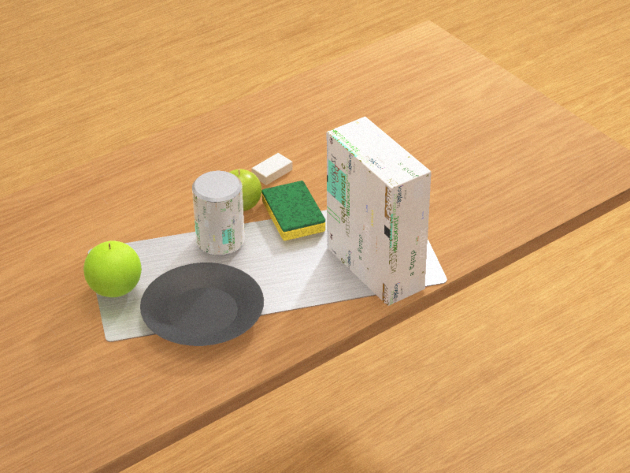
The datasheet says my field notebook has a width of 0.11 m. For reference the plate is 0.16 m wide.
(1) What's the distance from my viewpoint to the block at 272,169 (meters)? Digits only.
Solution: 2.14
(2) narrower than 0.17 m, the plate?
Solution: yes
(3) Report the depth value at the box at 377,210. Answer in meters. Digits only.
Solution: 1.86
